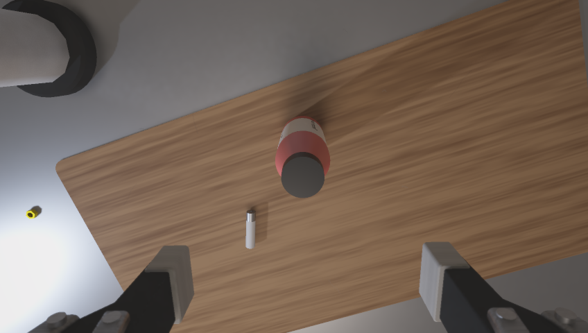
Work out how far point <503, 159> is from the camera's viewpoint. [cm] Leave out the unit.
37.1
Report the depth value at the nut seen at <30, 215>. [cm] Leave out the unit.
40.2
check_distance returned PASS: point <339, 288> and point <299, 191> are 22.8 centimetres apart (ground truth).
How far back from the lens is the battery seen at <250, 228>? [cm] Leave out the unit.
39
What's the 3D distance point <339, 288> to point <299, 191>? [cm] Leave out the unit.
22.8
